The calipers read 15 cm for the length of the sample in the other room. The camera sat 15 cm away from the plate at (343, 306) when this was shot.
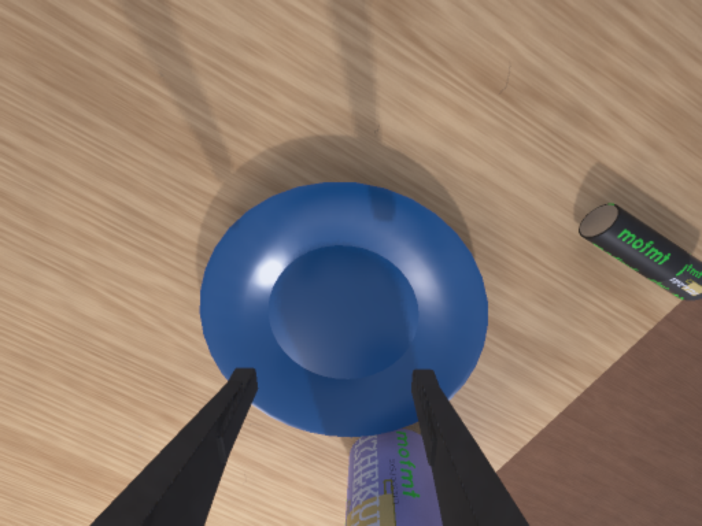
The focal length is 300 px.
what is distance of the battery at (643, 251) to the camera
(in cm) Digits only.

12

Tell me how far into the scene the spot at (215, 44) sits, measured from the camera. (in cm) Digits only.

12

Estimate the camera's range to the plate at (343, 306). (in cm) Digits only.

15

